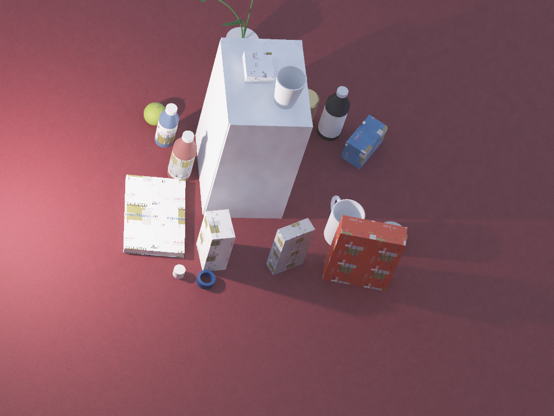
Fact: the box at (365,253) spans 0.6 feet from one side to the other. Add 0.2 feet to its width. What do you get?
0.8 feet

